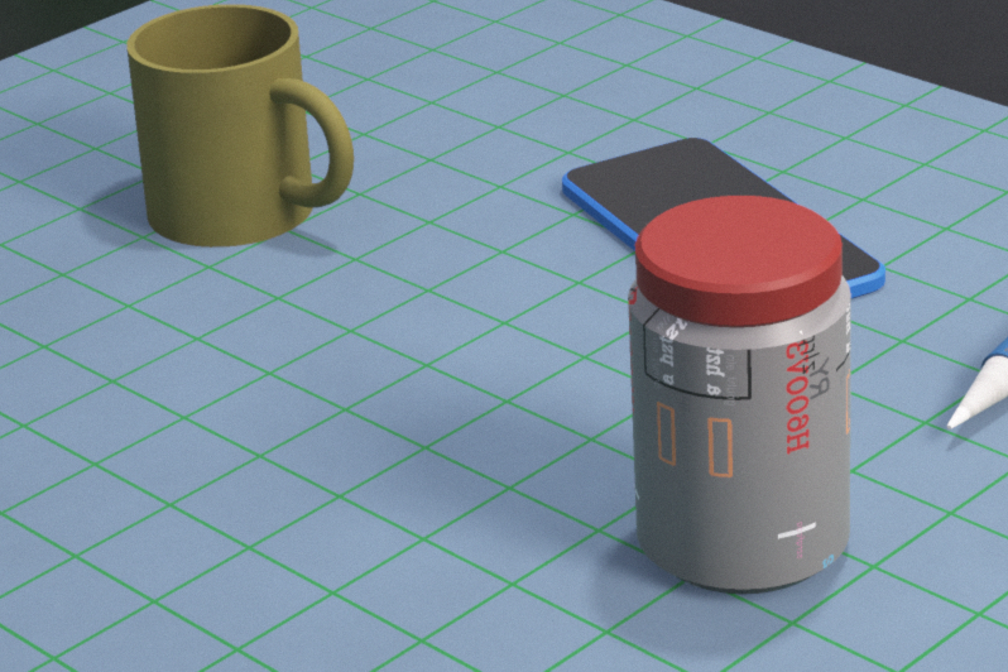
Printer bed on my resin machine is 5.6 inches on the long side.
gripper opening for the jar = 2.7 inches
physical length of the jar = 5 inches
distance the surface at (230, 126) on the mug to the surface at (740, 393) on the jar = 12.8 inches
